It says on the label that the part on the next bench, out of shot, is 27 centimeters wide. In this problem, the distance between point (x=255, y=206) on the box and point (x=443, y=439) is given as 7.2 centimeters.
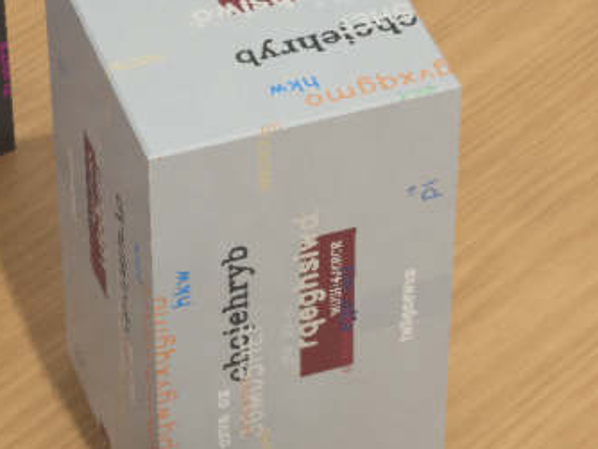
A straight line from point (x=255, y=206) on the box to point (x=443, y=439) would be 7.2 centimeters long.
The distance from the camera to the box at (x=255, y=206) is 50.9 centimeters.
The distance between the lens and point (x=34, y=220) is 62.5 centimeters.
